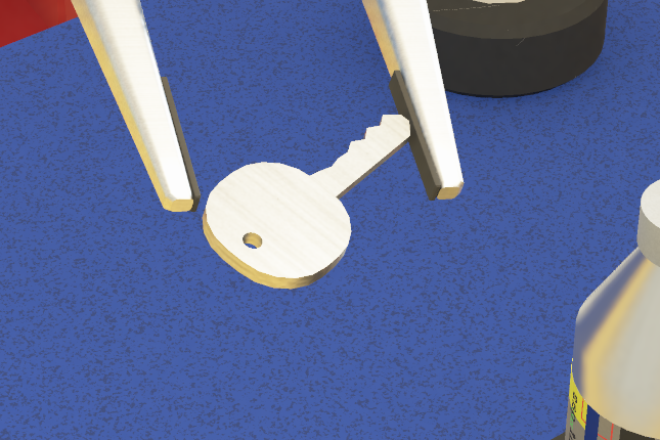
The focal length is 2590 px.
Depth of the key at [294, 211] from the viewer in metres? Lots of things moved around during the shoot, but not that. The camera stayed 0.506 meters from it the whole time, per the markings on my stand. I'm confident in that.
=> 0.506 meters.
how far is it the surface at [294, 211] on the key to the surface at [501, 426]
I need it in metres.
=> Approx. 0.389 meters.
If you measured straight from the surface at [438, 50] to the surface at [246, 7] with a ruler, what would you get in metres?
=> Approx. 0.103 meters.
